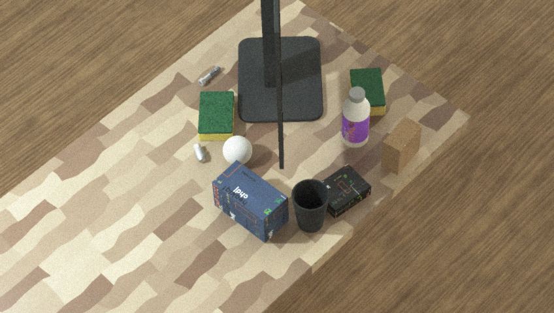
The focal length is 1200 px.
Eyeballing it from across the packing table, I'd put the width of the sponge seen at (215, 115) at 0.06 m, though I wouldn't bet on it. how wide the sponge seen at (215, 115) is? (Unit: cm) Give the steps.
Distance from the camera: about 235.5 cm
Edge pixels: (198, 116), (233, 116)
Apparent size = 233 - 198 = 35 px
Physical size = distance from the camera * apparent size / focal length = 235.5 * 35 / 1200 = 6.9 cm
